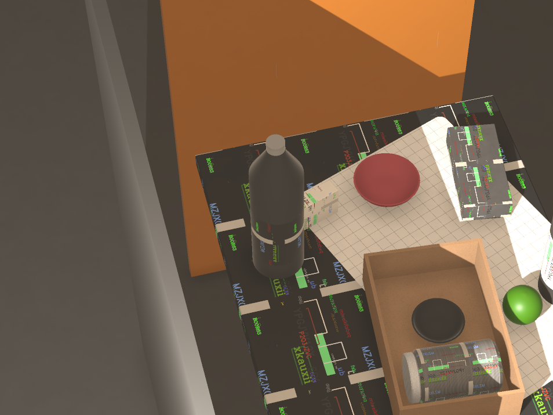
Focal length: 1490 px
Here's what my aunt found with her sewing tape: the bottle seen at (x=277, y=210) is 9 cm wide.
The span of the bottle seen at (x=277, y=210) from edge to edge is 9 cm.
